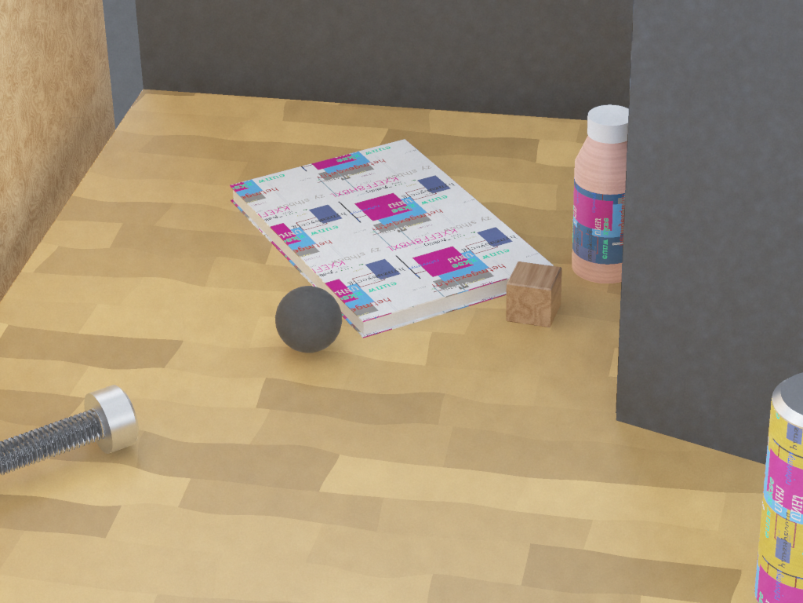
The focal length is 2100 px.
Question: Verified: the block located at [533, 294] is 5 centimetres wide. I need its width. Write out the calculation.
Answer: Real size = 5.0 cm (given)
There's nothing to calculate: the width is 5.0 cm.
